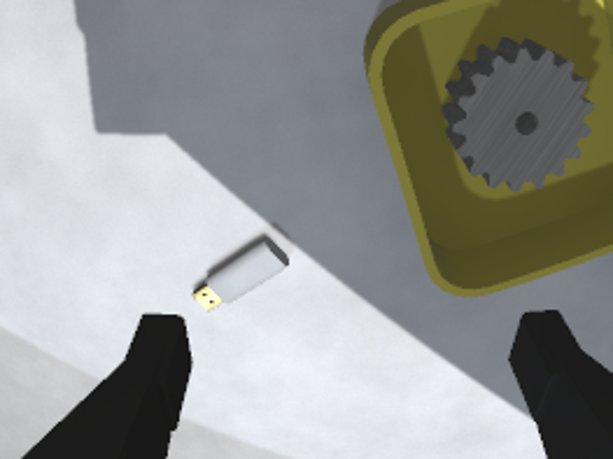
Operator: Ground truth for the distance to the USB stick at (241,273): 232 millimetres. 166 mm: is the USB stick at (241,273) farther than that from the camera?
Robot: Yes.
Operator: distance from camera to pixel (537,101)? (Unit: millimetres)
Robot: Roughly 169 mm.
